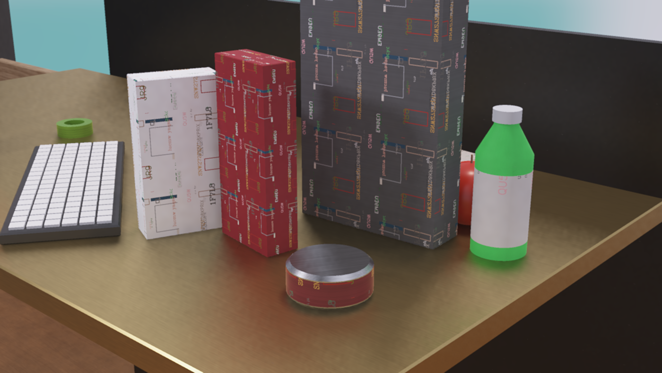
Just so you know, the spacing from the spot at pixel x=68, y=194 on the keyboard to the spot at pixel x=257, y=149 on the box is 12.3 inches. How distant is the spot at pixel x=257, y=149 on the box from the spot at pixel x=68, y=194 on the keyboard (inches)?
12.3 inches
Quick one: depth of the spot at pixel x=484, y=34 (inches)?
51.7 inches
